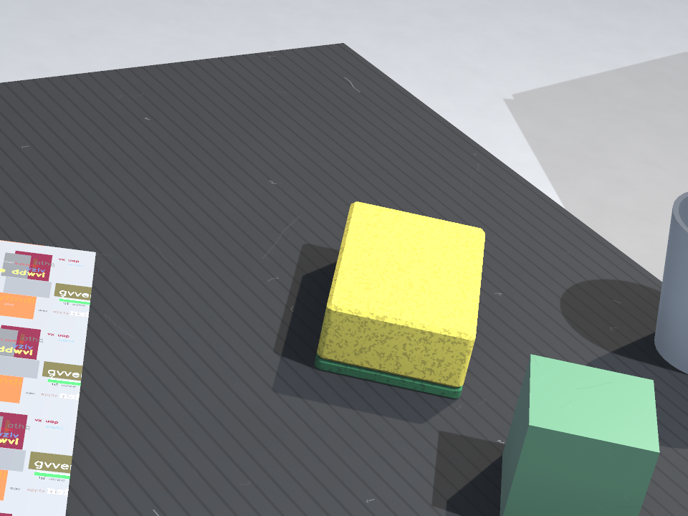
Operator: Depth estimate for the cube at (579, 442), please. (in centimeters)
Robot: 78.1 cm
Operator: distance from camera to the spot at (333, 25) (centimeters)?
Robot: 315.6 cm
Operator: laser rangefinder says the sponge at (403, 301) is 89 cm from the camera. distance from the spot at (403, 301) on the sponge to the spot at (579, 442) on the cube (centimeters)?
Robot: 14.1 cm
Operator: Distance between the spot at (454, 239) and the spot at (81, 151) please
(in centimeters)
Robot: 23.1 cm
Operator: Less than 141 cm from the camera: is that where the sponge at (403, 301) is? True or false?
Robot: true
